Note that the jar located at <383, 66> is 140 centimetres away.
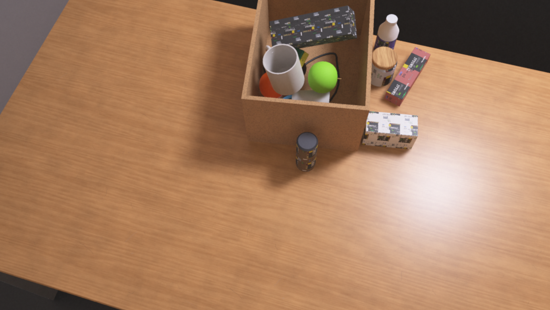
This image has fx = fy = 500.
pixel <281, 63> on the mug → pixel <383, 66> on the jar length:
29.4 centimetres
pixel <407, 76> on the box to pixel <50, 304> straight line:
167.2 centimetres
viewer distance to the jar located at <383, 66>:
140 centimetres
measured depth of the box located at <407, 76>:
145.6 centimetres
